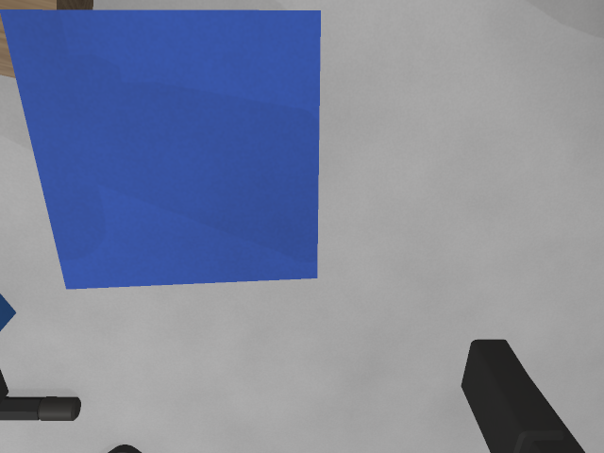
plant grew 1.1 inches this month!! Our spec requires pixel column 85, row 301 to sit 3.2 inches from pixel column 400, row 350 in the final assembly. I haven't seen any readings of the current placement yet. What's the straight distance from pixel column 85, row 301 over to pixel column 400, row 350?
about 4.7 inches

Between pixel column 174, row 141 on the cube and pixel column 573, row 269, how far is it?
about 6.2 inches

